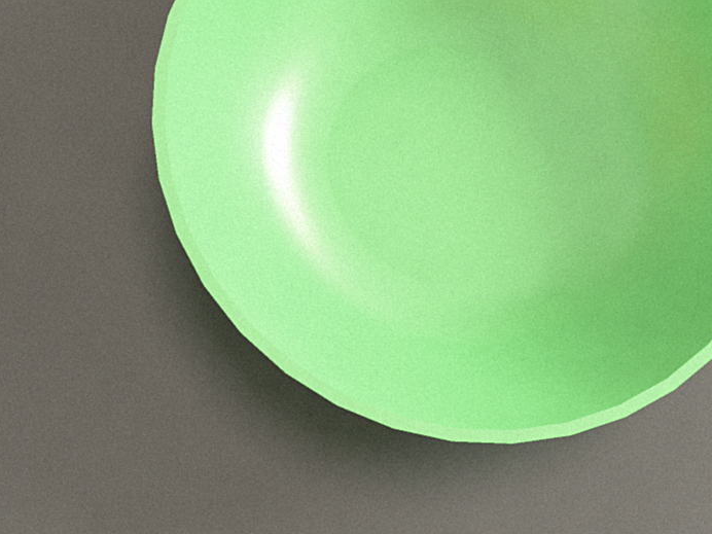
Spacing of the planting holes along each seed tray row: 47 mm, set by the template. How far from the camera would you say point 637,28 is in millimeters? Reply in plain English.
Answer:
About 428 mm from the camera.
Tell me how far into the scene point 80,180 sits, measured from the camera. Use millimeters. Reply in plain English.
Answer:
About 419 mm.
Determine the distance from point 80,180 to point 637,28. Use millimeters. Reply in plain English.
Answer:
I get 153 mm.
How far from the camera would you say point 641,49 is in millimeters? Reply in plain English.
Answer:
429 mm.
